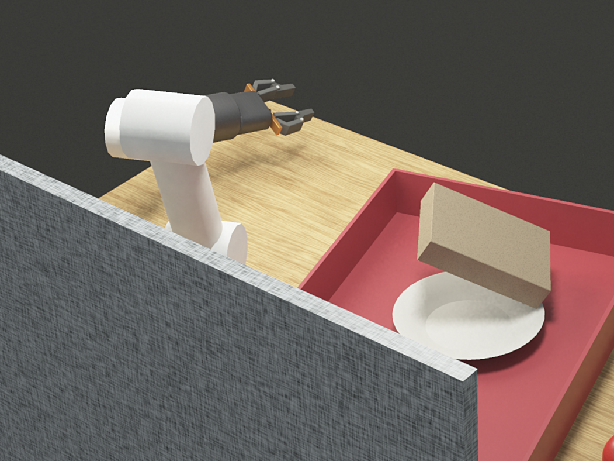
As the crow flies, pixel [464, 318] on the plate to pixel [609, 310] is 0.21 m.
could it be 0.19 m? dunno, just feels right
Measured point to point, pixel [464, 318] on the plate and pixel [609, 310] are 0.21 m apart.
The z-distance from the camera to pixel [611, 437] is 2.1 m.
